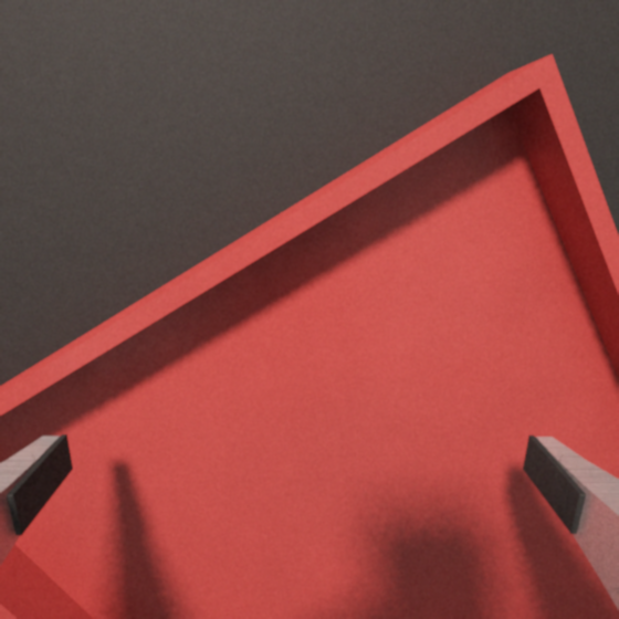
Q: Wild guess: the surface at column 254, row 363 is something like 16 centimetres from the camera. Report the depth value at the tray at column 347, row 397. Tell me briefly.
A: It's roughly 11.6 centimetres from the lens.
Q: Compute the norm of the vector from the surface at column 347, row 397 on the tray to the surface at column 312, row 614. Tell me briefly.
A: Roughly 7.5 centimetres in a straight line.
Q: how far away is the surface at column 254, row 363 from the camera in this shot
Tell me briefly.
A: The surface at column 254, row 363 sits about 11.2 centimetres away.
